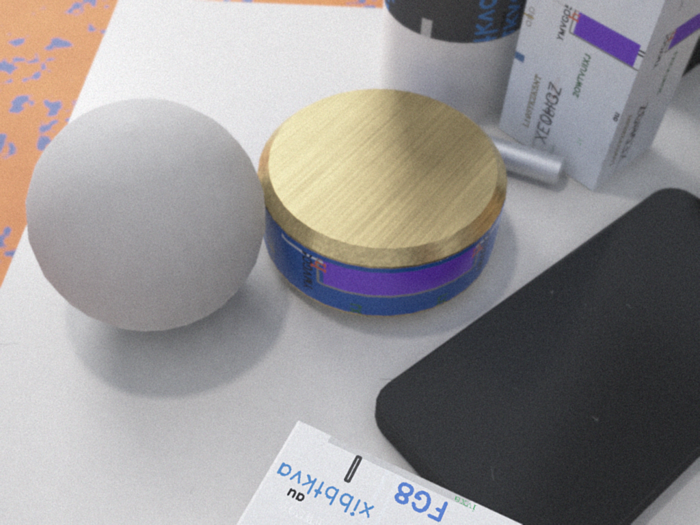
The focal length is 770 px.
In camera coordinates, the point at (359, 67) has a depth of 0.35 m.
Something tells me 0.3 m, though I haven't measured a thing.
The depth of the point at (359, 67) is 0.35 m.
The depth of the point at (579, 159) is 0.3 m.
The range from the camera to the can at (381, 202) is 0.25 m.
